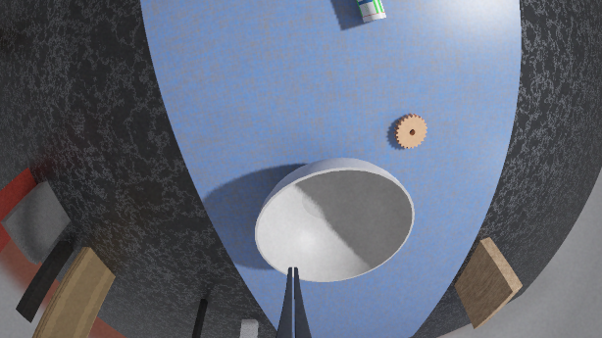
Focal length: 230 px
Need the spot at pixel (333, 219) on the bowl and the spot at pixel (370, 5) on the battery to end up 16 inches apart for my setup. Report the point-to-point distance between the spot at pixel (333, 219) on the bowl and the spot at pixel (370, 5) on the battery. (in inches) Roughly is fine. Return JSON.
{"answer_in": 12}
